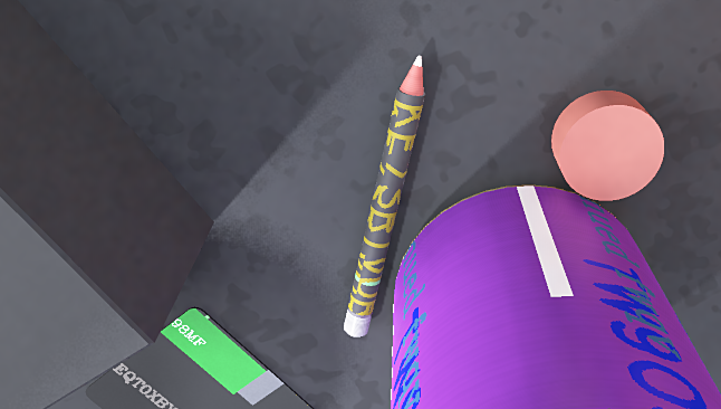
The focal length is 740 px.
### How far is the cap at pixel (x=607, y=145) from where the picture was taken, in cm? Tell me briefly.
19 cm from the camera.

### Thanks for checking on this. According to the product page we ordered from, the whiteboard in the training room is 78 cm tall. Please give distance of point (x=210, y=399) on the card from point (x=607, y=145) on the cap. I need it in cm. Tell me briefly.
About 15 cm apart.

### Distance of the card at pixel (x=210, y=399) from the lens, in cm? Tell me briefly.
Looks like 25 cm.

